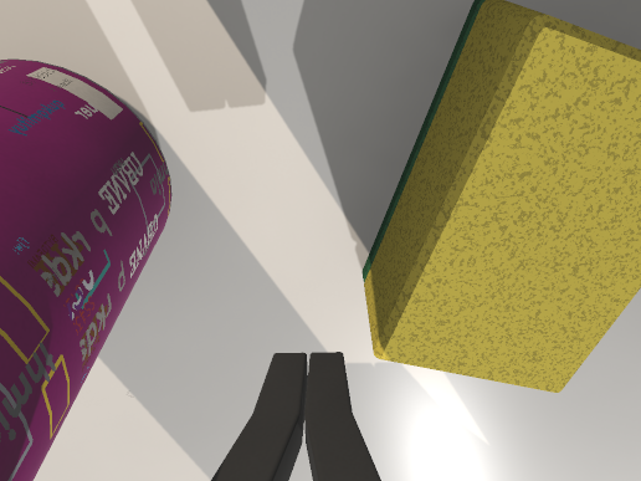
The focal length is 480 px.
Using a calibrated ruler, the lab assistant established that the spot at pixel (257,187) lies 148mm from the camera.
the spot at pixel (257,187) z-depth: 148mm
